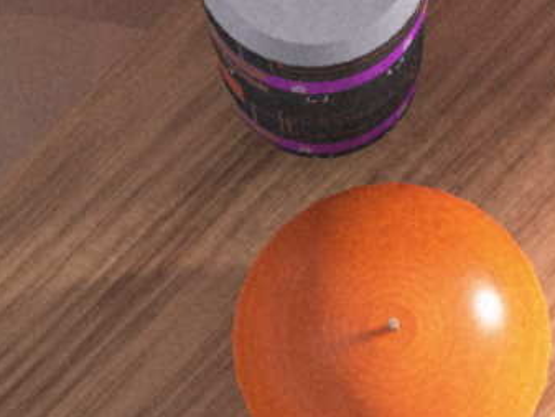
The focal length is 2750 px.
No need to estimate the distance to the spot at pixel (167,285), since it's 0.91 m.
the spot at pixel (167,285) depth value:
0.91 m
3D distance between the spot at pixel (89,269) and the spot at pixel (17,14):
0.48 m
